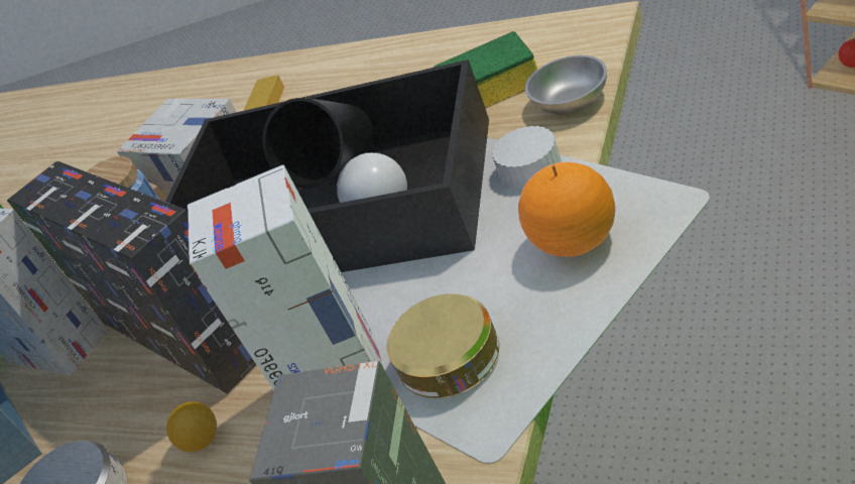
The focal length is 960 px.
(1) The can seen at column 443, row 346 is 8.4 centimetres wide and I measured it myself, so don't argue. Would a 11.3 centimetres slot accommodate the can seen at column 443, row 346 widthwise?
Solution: yes
